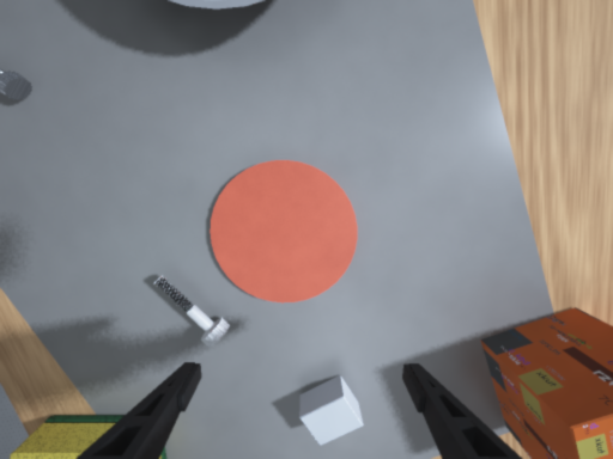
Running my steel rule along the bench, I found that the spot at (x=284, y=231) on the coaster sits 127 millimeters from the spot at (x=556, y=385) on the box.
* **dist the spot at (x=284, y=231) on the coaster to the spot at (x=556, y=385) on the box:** 127 millimeters.
